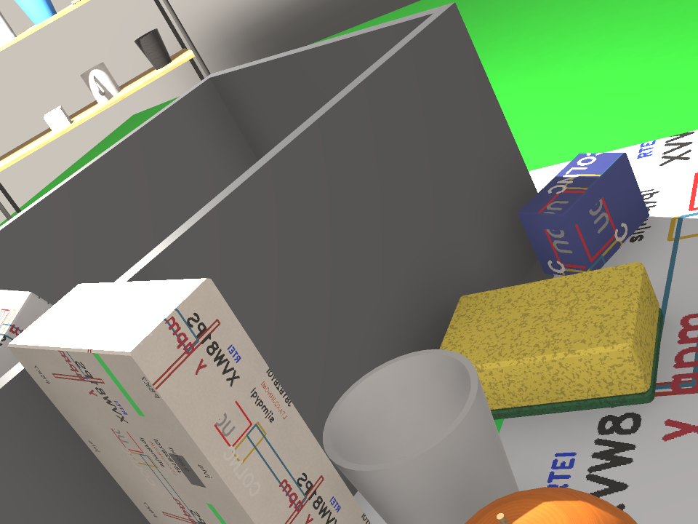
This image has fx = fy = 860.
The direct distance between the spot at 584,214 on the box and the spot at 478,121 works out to 84 mm.
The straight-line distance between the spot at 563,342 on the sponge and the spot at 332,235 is 126 mm.
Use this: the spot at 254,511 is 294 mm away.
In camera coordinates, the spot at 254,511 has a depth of 294 mm.
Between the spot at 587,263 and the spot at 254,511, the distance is 288 mm.
